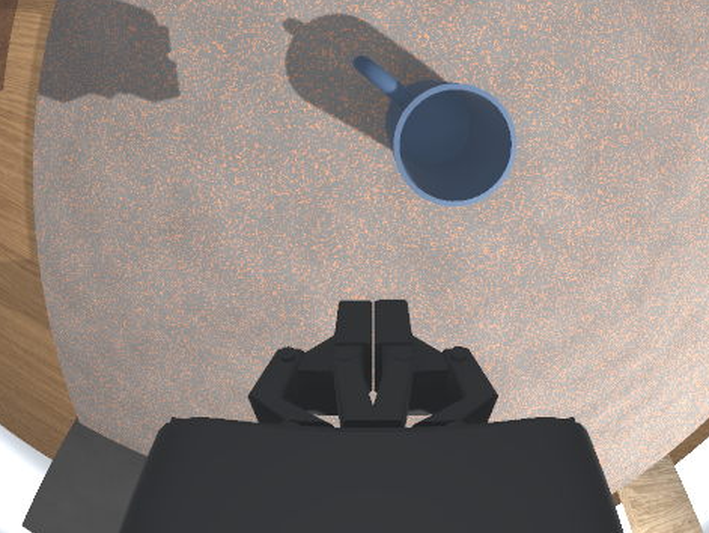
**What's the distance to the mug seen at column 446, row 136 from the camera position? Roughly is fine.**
24 centimetres

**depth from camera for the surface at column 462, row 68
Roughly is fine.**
22 centimetres

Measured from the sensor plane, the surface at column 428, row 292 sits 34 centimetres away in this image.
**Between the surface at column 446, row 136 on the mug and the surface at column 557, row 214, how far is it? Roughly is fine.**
13 centimetres

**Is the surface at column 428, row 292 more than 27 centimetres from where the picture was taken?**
yes

